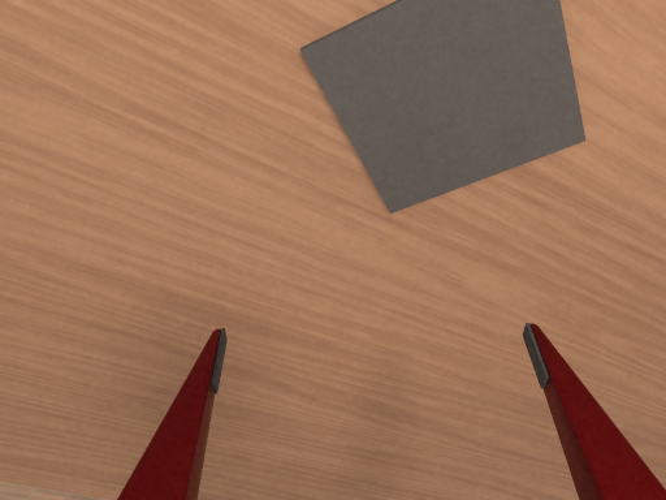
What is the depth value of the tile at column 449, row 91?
around 21 cm
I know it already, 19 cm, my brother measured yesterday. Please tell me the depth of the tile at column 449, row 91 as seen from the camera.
19 cm
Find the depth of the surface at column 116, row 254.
around 24 cm
